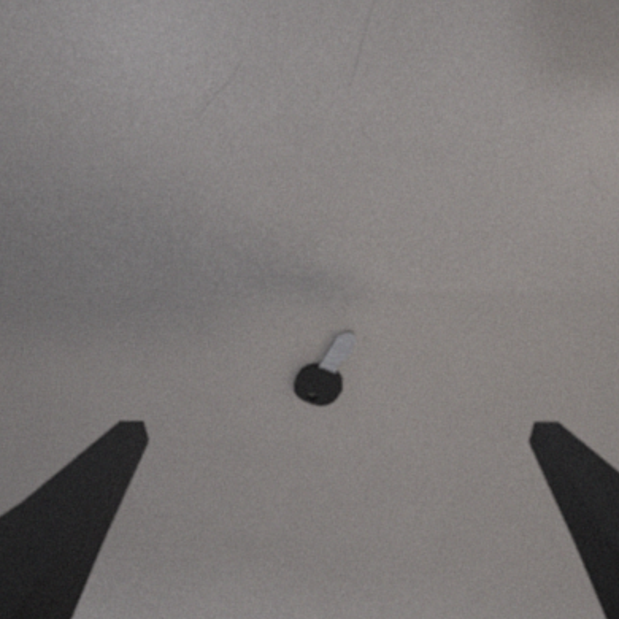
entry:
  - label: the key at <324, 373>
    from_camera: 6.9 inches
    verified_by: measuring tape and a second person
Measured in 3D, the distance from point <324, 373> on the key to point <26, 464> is 6.1 inches.
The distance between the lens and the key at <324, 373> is 6.9 inches.
